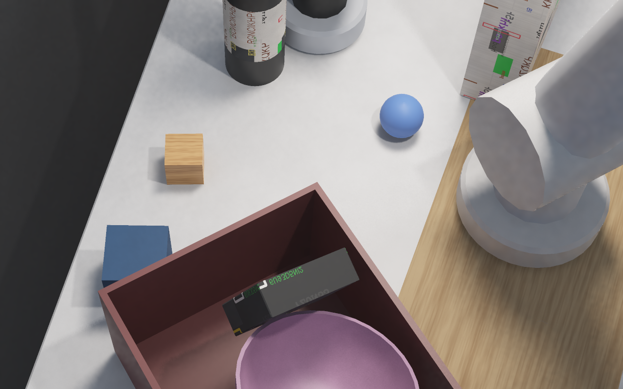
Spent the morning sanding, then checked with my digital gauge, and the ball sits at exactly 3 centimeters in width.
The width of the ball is 3 centimeters.
